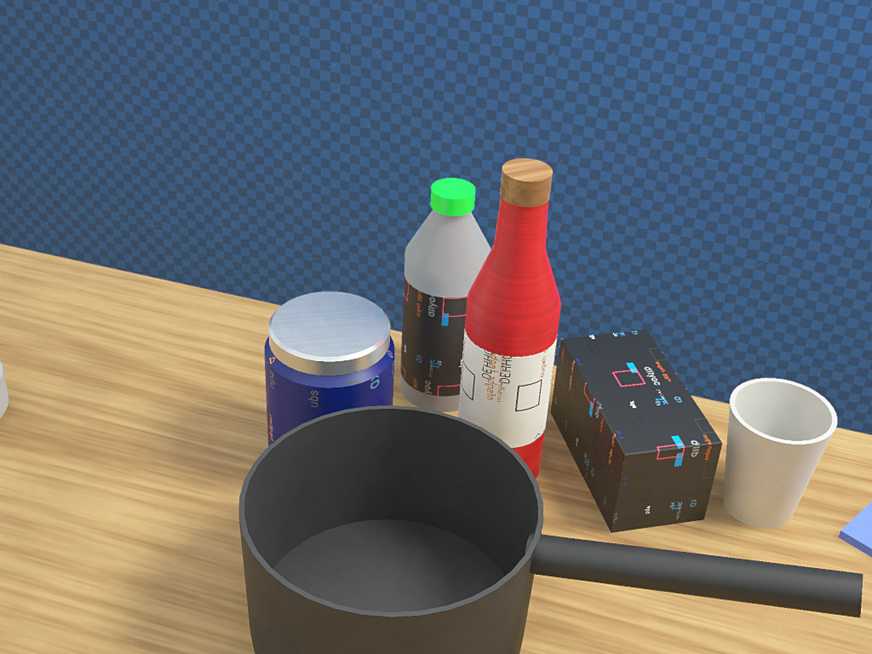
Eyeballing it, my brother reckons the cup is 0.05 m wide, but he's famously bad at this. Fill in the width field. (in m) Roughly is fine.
0.06 m
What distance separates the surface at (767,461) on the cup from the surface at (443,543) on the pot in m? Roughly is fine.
0.21 m
